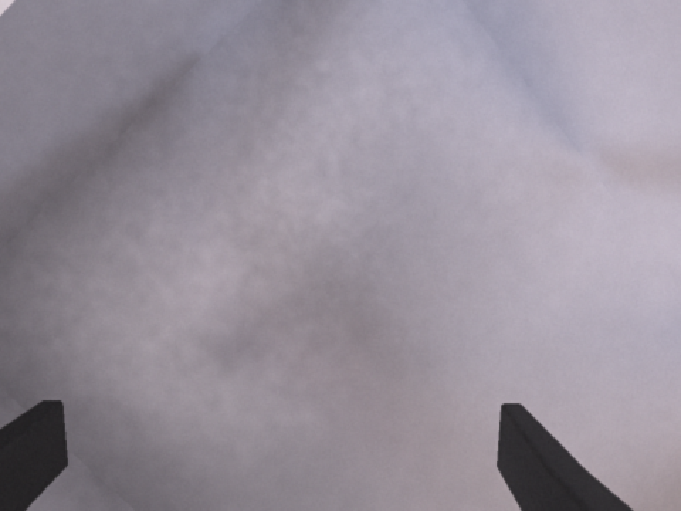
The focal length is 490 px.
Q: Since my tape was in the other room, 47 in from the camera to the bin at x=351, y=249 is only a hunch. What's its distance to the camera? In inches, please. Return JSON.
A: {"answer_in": 5.4}
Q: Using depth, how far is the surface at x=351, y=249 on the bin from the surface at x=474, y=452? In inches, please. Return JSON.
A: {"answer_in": 2.9}
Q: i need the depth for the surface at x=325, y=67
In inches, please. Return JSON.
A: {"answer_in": 5.1}
